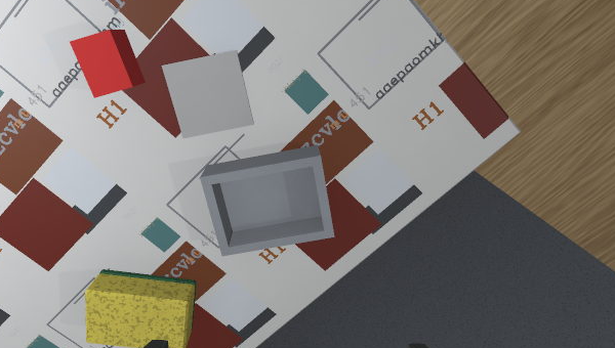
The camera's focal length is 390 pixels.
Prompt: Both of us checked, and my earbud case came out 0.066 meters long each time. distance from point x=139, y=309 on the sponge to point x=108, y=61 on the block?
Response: 0.21 meters

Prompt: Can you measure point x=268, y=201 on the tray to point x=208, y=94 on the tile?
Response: 0.104 meters

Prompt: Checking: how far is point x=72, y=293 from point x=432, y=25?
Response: 0.402 meters

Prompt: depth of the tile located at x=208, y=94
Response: 0.306 meters

